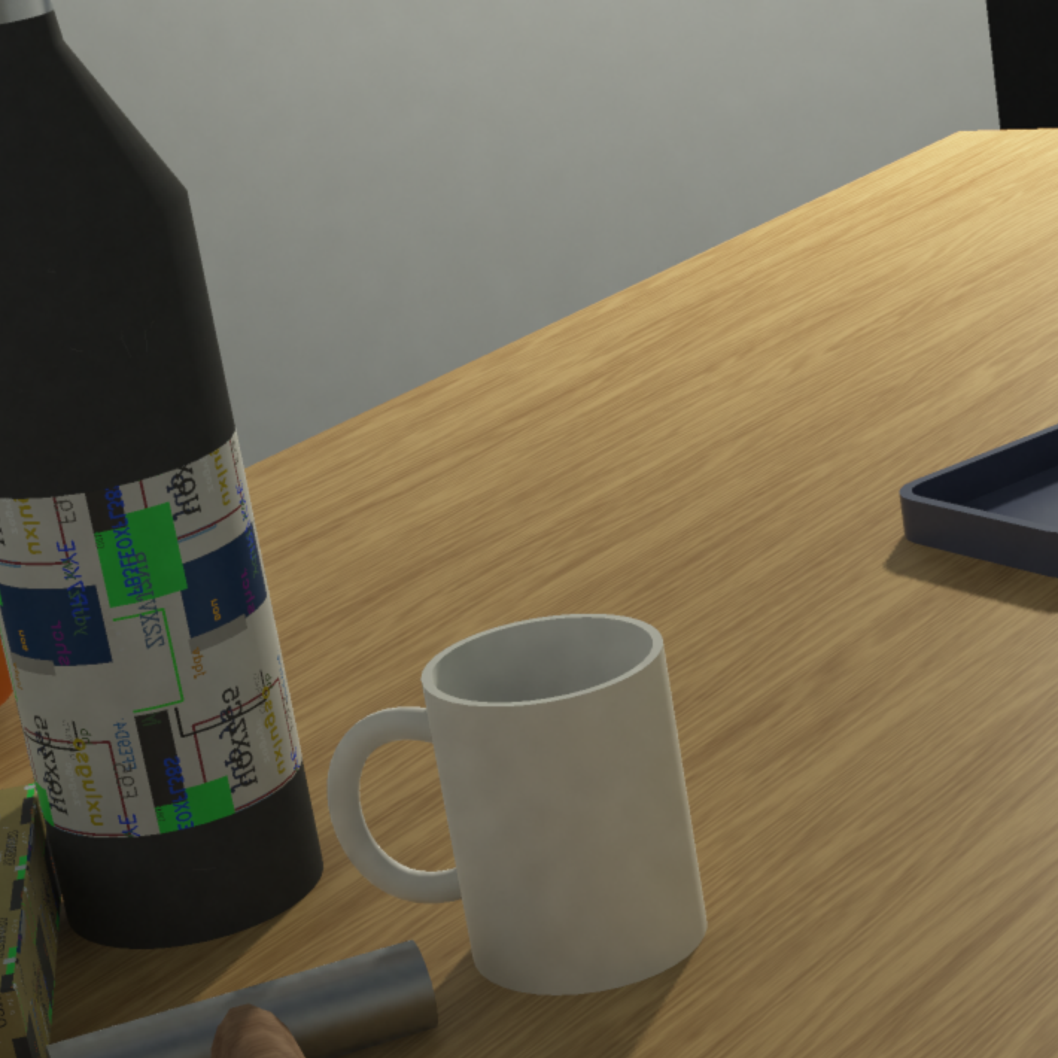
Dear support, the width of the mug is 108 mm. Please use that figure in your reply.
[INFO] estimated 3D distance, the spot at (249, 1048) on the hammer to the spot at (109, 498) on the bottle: 182 mm
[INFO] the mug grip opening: 108 mm
